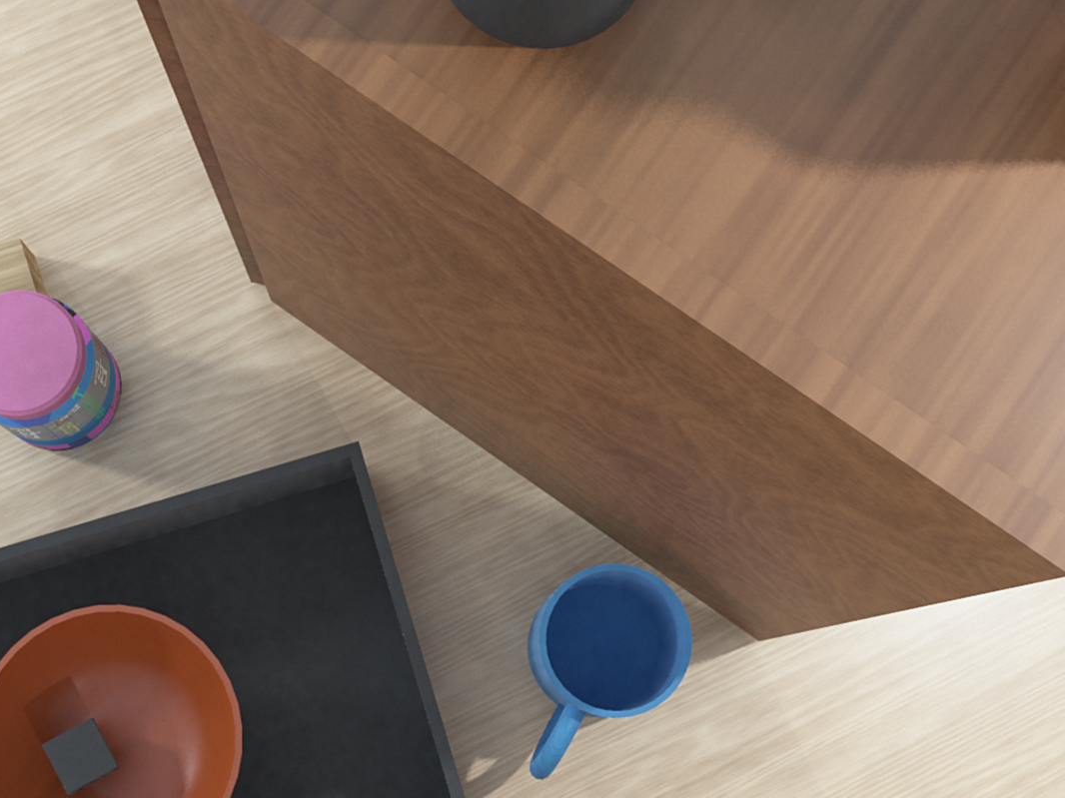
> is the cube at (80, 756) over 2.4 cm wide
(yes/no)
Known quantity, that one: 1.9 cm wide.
no
